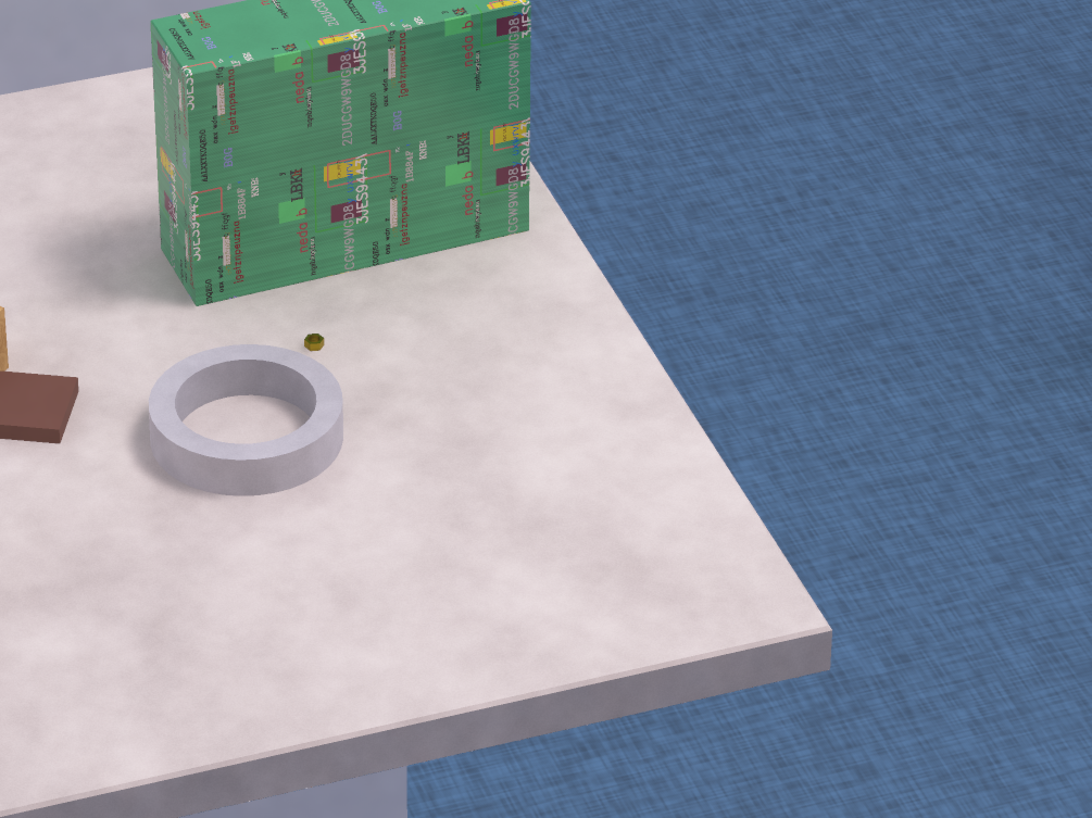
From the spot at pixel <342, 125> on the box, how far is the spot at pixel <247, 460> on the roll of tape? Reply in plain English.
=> ~0.22m
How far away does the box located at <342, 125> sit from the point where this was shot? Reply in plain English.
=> I'd say 2.58m.
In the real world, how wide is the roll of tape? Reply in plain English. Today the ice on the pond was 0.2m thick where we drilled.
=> Roughly 0.1m.
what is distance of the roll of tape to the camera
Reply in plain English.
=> 2.46m or so.
